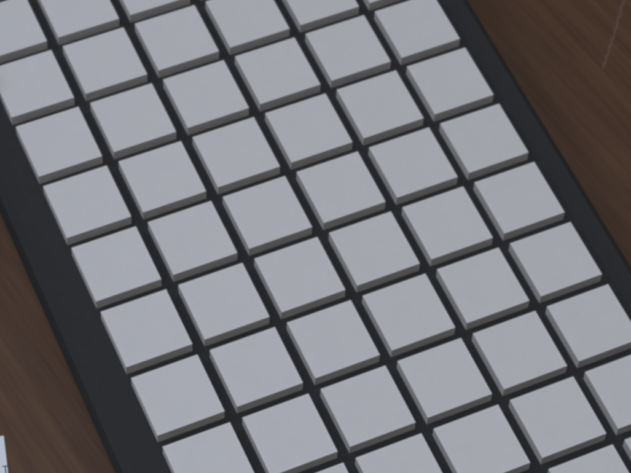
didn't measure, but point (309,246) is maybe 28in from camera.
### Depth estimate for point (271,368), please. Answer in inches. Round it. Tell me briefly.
21in.

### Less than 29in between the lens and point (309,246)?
yes

